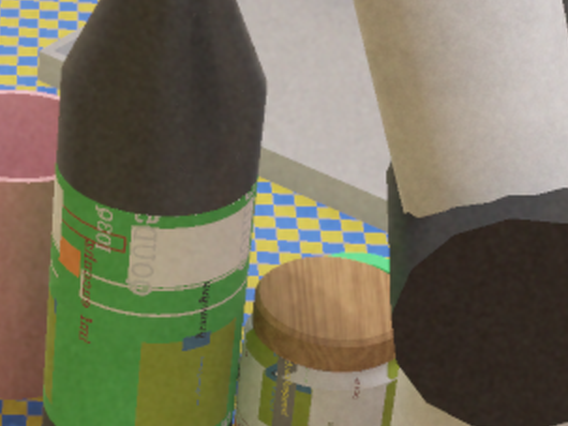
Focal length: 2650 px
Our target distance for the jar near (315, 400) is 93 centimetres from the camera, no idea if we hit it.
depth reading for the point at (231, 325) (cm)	100.8
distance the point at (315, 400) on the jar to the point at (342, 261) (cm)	6.4
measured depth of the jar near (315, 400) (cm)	100.5
